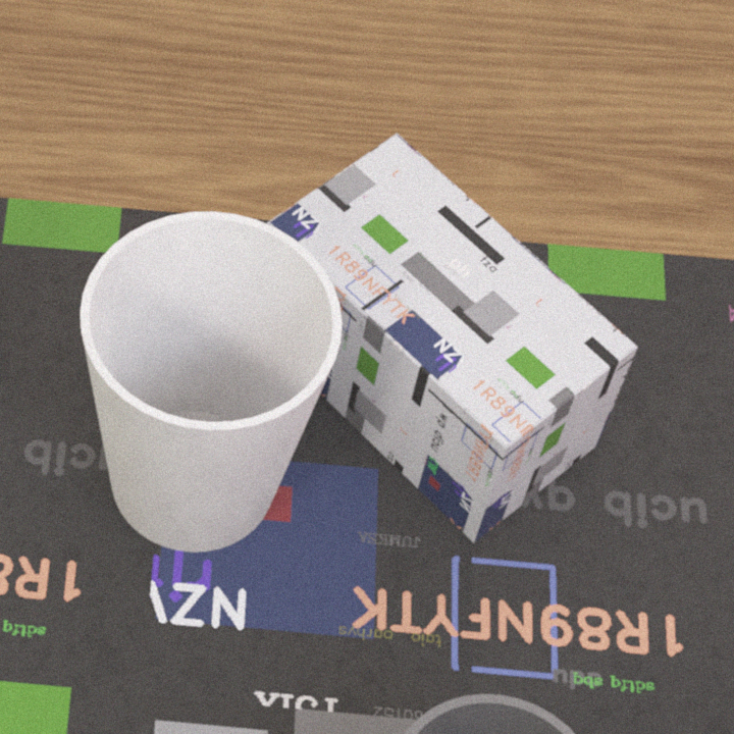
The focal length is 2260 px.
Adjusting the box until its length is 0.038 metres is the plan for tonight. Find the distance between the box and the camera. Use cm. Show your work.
True size ≈ 14.4 cm
Edges: (303, 199), (573, 462)
Size in the image = √((573 − 303)² + (462 − 199)²) = 377 px
Distance = focal length × true size / size in the image = 2260 × 14.4 / 377 = 86.3 cm
